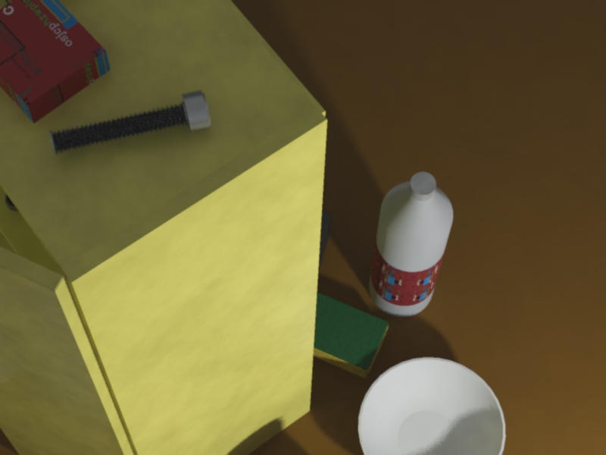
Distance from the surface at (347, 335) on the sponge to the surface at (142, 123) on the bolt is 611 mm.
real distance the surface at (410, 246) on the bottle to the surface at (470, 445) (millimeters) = 236
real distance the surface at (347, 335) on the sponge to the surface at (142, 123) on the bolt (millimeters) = 611
